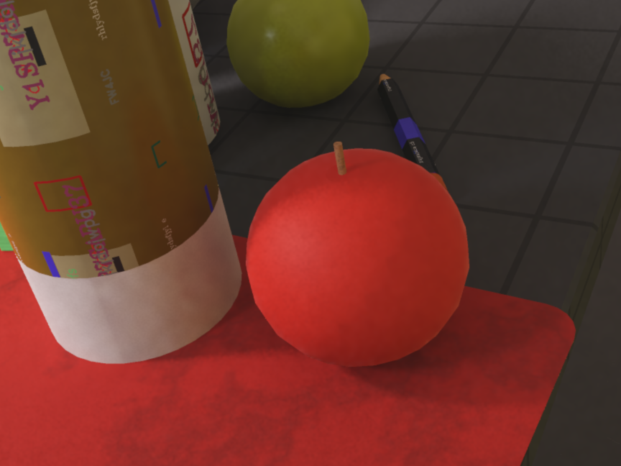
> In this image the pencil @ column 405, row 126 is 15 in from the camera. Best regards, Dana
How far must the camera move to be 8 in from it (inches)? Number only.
7
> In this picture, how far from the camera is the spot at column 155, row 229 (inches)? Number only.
10.9
